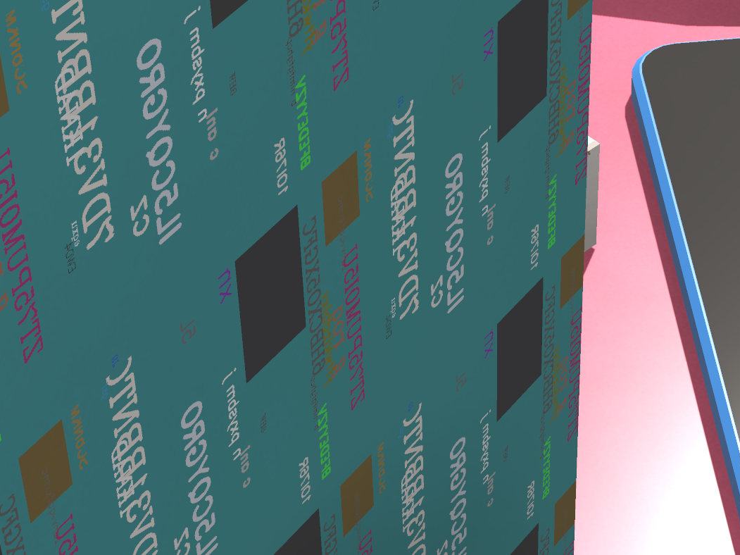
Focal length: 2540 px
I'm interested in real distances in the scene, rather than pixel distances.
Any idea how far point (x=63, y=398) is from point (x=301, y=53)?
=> Around 0.046 m
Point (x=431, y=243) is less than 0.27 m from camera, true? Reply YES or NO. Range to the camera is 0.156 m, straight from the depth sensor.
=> YES
